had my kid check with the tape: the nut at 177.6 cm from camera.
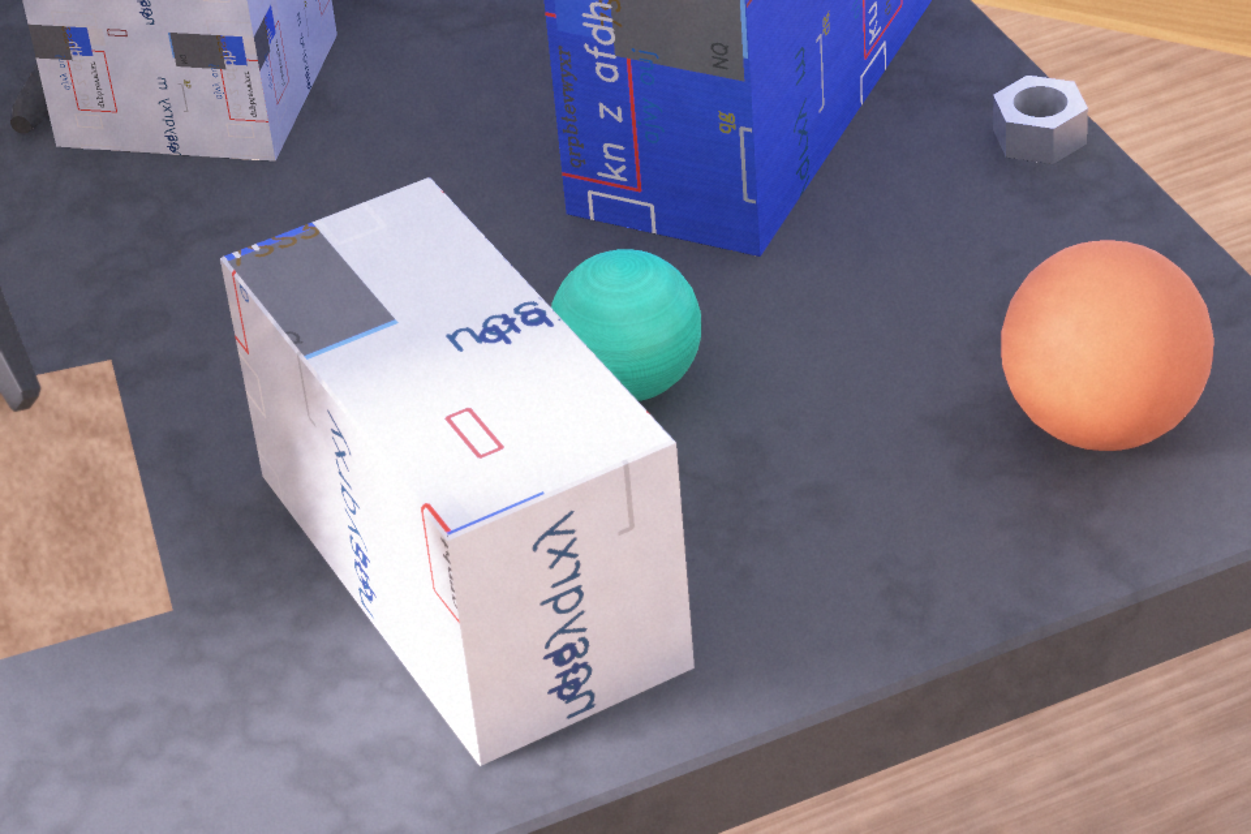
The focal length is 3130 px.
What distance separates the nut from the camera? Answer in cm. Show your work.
Depth = 177.6 cm (from the question)
So the depth is 177.6 cm.
